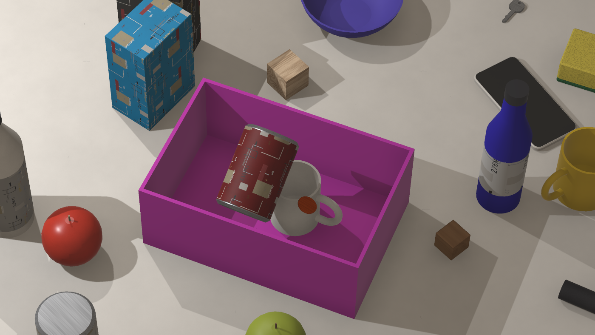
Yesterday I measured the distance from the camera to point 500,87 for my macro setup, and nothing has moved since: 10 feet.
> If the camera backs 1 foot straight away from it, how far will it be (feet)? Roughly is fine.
11
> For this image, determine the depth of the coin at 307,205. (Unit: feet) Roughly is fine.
9
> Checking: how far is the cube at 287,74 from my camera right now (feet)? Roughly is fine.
10
